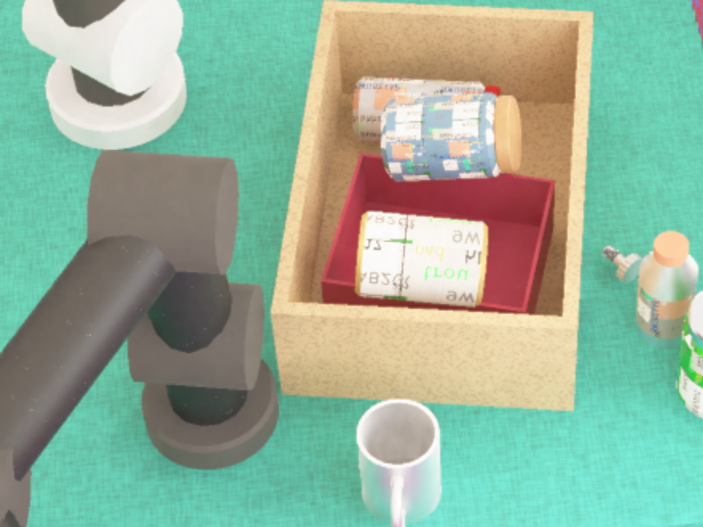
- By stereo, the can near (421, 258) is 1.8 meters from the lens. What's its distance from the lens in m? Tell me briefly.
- It's 1.8 meters away.
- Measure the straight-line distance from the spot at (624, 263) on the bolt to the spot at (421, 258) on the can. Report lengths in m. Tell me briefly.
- I get 0.23 meters.
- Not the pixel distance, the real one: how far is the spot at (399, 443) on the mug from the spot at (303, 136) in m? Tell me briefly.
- It comes to 0.31 meters.
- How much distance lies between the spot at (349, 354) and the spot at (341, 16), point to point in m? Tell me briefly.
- It comes to 0.38 meters.
